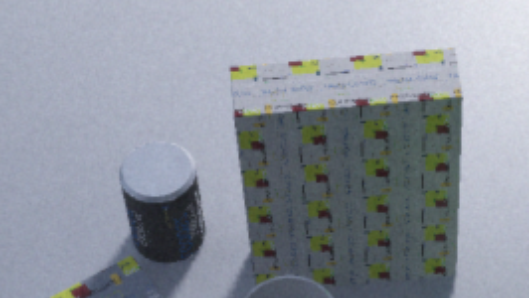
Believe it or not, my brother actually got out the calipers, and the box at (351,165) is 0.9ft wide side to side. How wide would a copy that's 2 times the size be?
1.8ft
